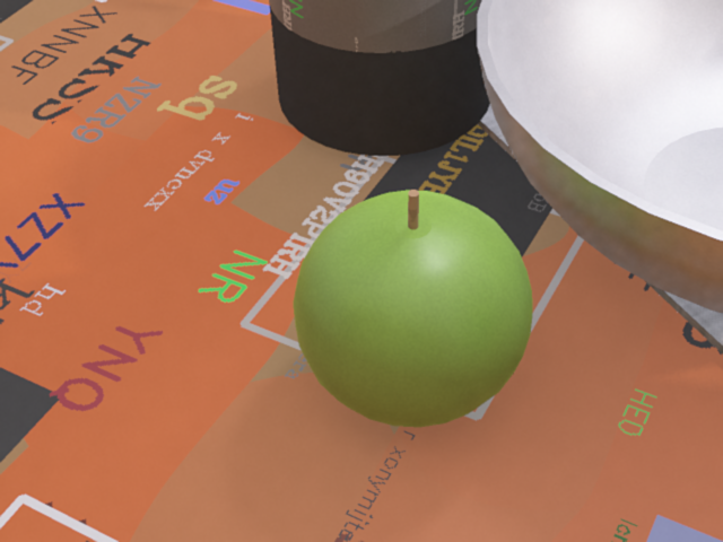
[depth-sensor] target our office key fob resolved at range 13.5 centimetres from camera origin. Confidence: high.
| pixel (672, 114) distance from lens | 35.8 centimetres |
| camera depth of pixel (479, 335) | 24.6 centimetres |
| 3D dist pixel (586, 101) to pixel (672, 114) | 3.2 centimetres |
